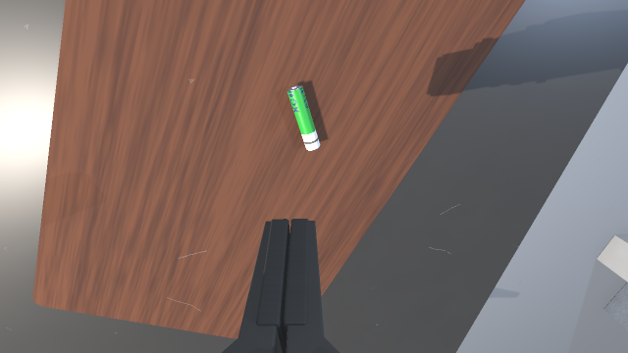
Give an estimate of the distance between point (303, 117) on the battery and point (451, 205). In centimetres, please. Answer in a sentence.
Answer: Between point (303, 117) on the battery and point (451, 205), the distance is 16.3 cm.
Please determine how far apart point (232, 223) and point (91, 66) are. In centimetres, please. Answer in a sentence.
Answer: The direct distance between point (232, 223) and point (91, 66) works out to 14 cm.
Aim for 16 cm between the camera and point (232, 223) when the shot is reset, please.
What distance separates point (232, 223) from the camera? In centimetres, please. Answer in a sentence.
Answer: The camera sees point (232, 223) at a depth of 24.1 cm.
